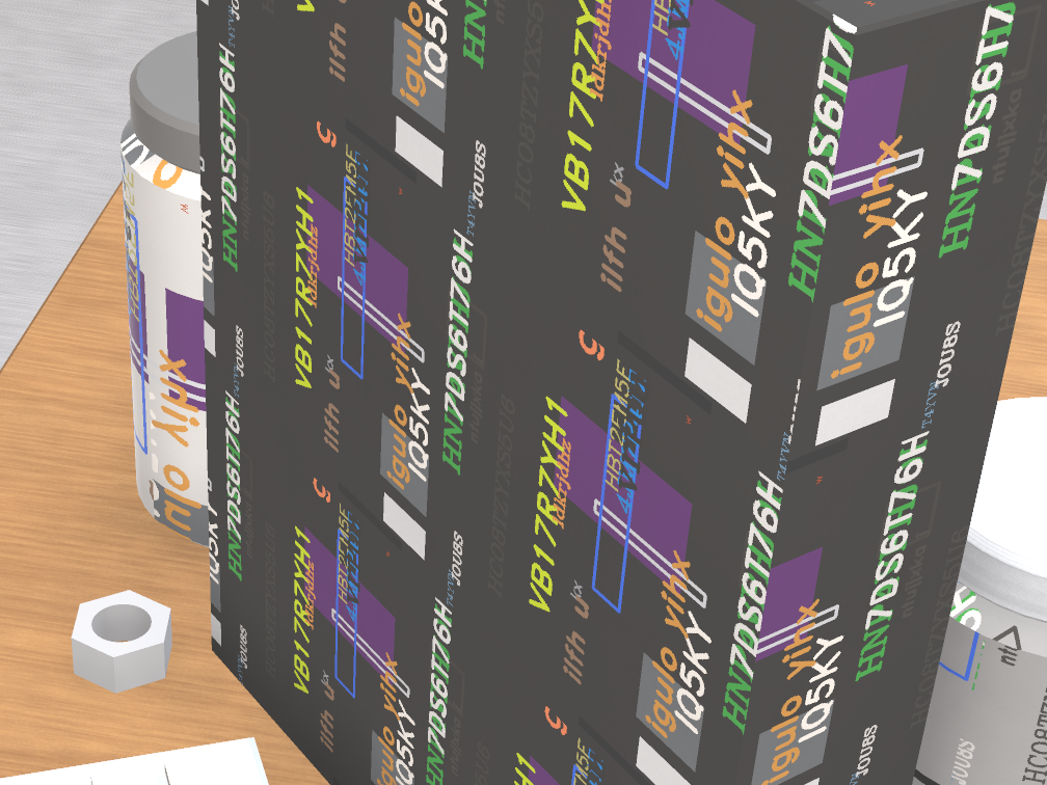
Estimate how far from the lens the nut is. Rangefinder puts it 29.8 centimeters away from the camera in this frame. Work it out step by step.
Distance from the camera ≈ 29.8 cm (from the question)
No estimate is needed, so the answer is 29.8 cm.
